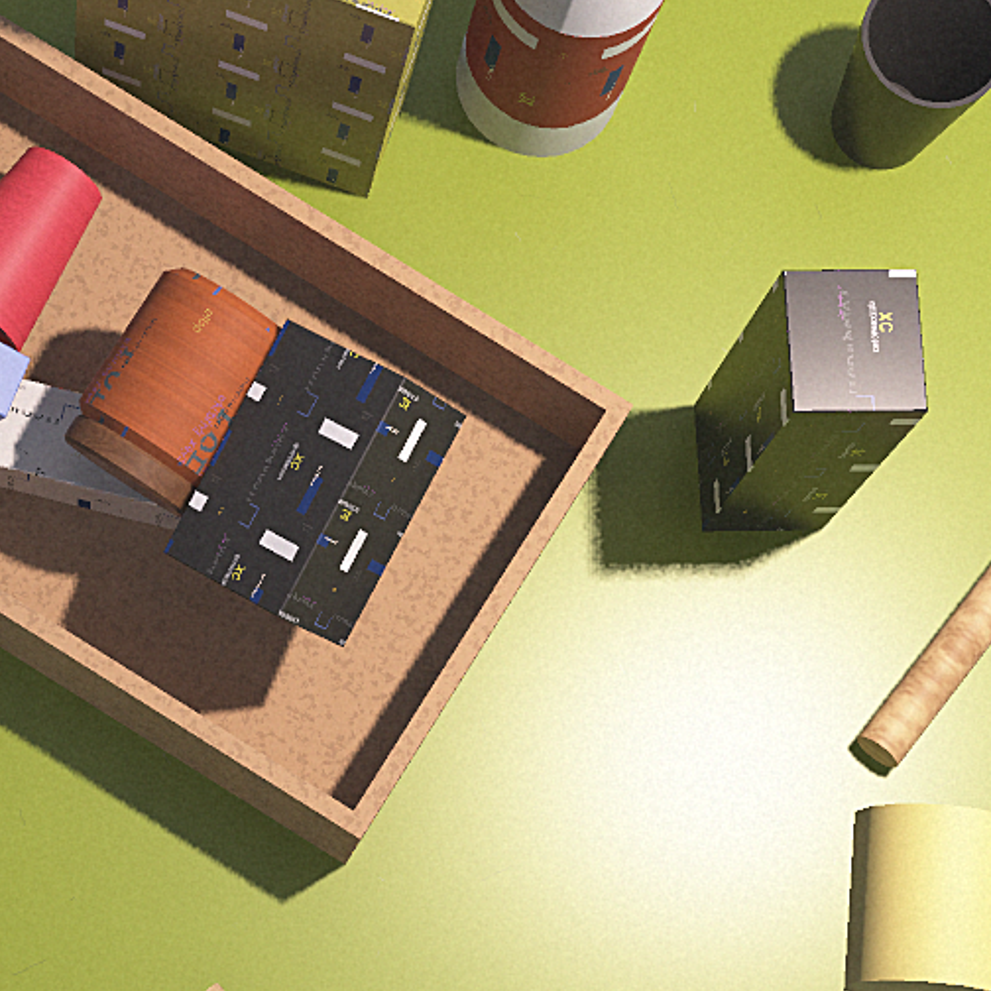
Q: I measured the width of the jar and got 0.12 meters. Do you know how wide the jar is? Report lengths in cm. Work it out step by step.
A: Real span = 12.0 cm (as stated)
So the width is 12.0 cm.
